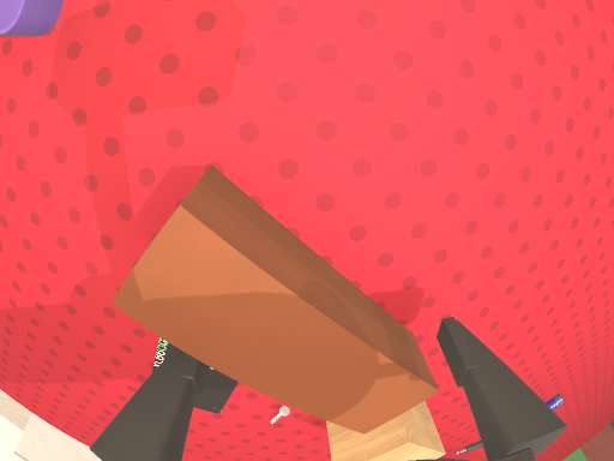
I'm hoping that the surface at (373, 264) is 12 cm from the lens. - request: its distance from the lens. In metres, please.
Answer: 0.145 m
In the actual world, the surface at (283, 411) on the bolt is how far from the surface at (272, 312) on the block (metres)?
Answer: 0.133 m
